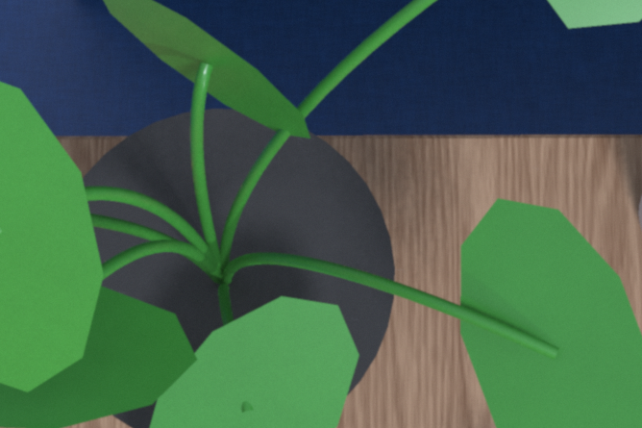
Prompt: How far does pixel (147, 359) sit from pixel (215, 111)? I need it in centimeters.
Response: 24 cm

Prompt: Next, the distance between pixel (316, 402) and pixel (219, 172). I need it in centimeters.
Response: 11.9 cm

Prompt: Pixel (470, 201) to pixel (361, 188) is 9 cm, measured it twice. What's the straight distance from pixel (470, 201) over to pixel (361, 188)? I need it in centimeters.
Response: 9 cm

